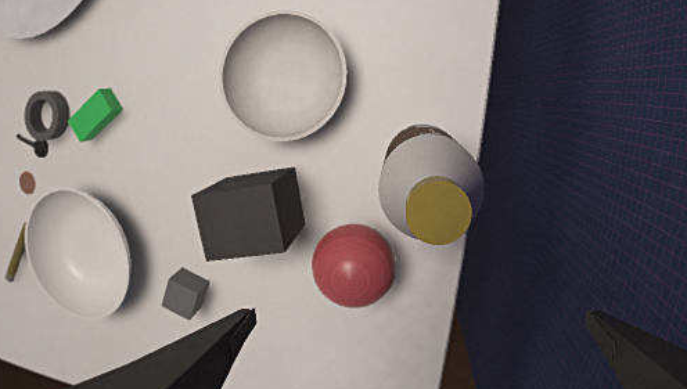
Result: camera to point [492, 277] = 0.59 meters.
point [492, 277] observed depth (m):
0.59
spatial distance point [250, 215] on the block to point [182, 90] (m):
0.143
